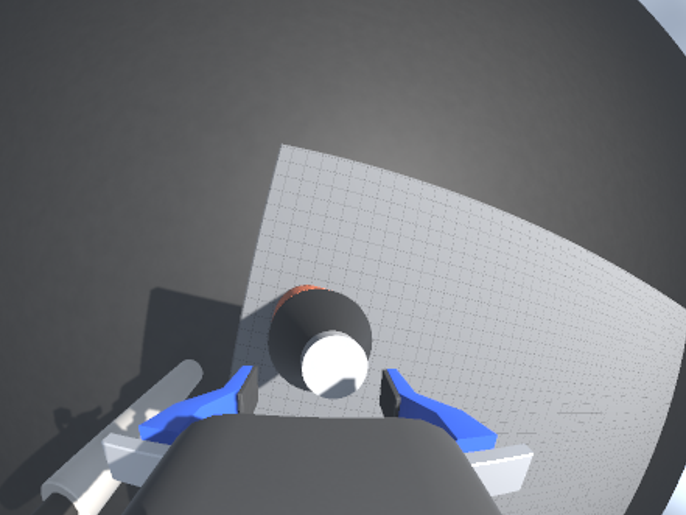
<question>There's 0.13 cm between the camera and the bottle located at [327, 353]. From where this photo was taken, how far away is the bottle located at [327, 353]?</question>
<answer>Roughly 14 cm. The 0.13 cm figure must have the wrong number or unit.</answer>
